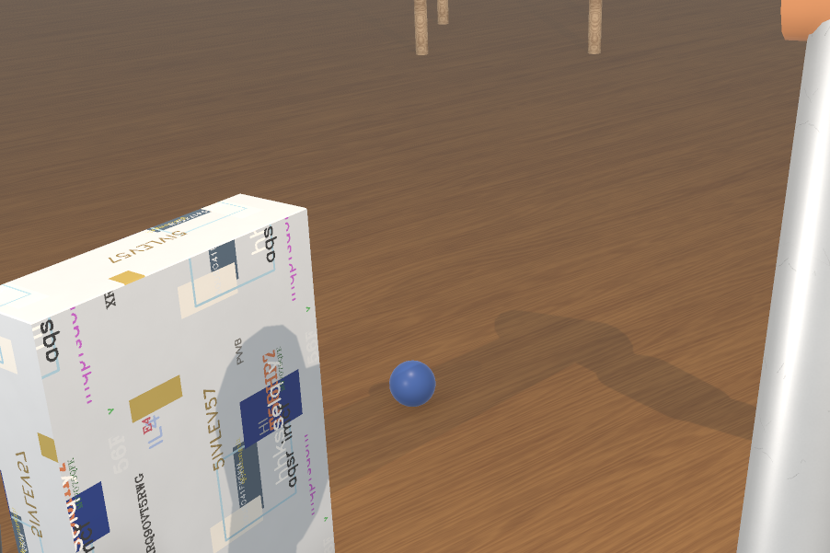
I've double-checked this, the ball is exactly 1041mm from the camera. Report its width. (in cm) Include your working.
Distance: about 104.1 cm, as given
Endpoints: (389, 383), (434, 383)
Apparent size = 434 - 389 = 45 px
Focal length: about 1140 px
Real size = distance * apparent size / focal length = 104.1 * 45 / 1140 = 4.1 cm
